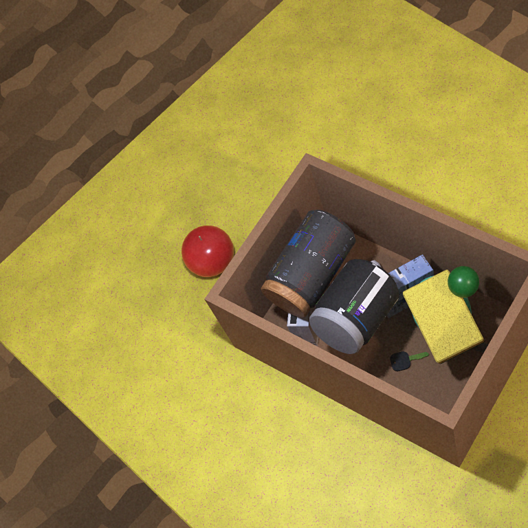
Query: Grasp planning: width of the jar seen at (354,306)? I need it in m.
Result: The jar seen at (354,306): about 0.08 m.
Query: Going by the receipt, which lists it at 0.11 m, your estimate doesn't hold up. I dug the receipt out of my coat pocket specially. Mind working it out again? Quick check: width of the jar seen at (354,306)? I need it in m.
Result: 0.11 m
